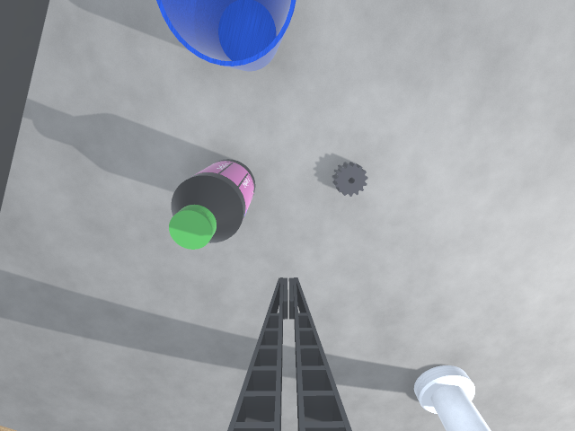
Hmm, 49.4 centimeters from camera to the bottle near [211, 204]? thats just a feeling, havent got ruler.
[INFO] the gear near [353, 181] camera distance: 28.9 centimeters
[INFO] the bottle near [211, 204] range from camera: 19.3 centimeters
